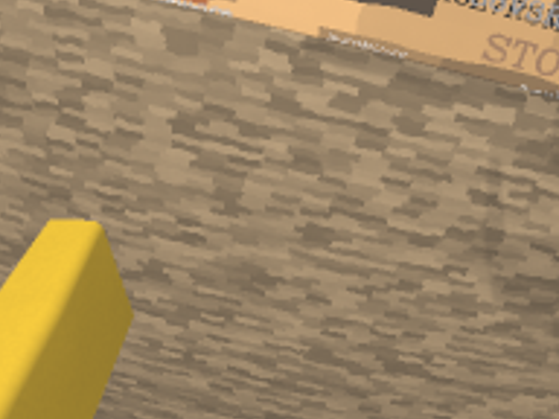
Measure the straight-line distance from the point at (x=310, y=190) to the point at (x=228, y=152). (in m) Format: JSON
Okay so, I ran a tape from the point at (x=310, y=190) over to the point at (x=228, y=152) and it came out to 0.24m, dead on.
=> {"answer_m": 0.24}
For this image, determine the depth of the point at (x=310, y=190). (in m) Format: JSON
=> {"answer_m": 2.22}
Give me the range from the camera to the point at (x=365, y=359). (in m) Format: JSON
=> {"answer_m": 2.65}
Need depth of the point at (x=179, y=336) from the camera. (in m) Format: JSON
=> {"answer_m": 2.72}
